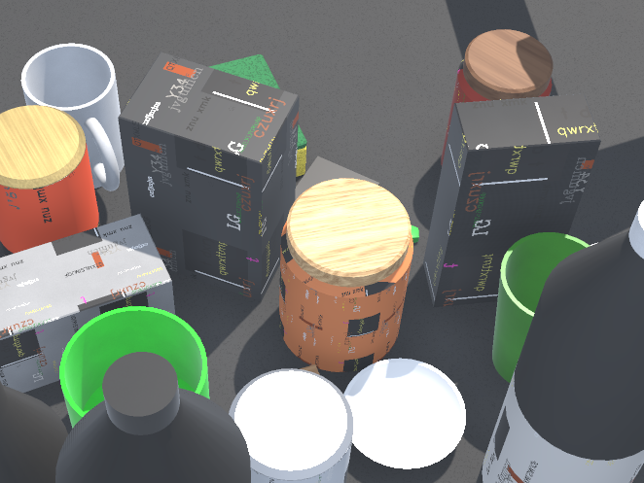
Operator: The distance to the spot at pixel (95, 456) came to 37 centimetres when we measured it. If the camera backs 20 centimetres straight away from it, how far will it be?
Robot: 57 centimetres
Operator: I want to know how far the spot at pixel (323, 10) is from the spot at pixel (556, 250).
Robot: 26.6 centimetres
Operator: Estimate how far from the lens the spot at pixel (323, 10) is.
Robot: 77.7 centimetres
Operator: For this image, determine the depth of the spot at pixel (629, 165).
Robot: 71.1 centimetres
